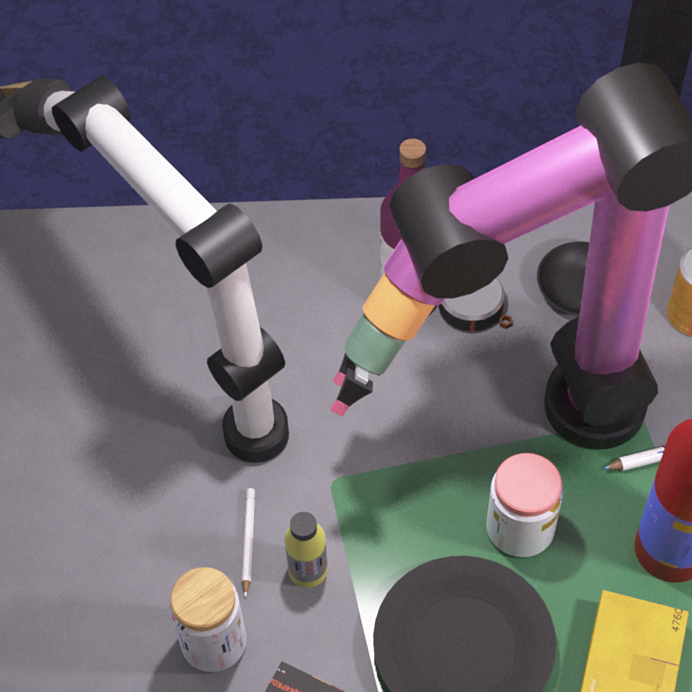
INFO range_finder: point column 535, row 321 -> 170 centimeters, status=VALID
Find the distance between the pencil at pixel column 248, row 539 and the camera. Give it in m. 1.55 m
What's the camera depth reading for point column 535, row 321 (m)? 1.7 m
